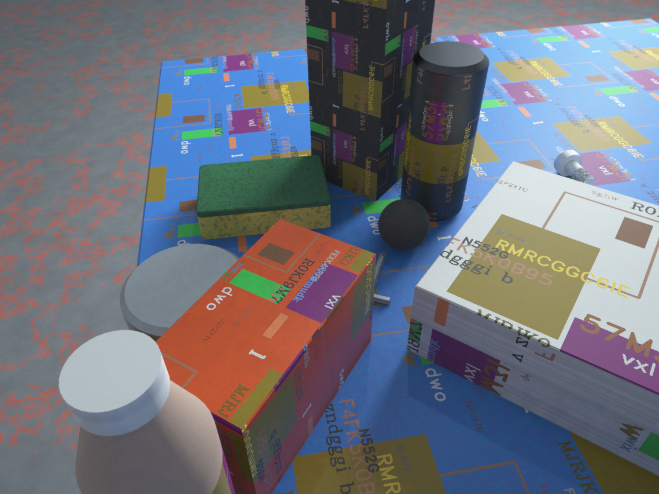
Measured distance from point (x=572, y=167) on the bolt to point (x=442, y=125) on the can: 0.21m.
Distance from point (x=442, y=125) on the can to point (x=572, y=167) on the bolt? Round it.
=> 0.21m, as you mentioned.
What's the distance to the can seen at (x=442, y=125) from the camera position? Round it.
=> The camera is 0.5m from the can seen at (x=442, y=125).
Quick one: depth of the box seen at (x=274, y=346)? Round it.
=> That's 0.34m.
